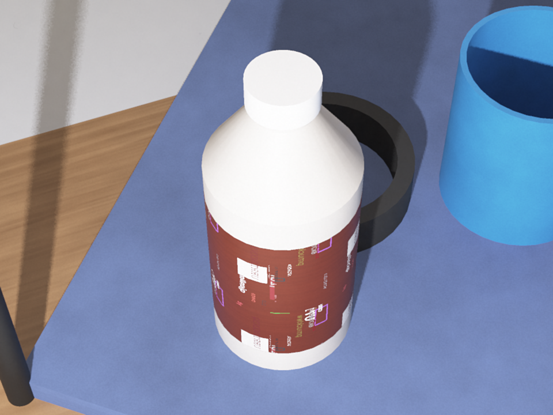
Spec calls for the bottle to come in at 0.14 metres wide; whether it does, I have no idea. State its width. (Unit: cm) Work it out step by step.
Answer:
Depth: about 46.7 cm
Opposite edges: (205, 210), (360, 210)
Span in pixels = 360 - 205 = 155 px
Focal length: about 1120 px
Actual span = depth * span in pixels / focal length = 46.7 * 155 / 1120 = 6.5 cm
